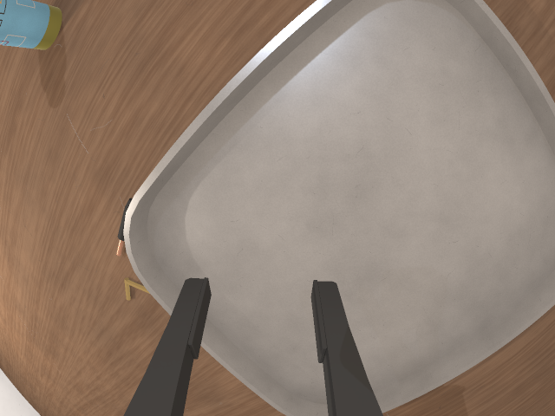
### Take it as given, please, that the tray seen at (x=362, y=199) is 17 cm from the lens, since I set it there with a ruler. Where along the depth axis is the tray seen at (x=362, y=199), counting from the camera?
17 cm

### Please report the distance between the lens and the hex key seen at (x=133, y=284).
23 cm

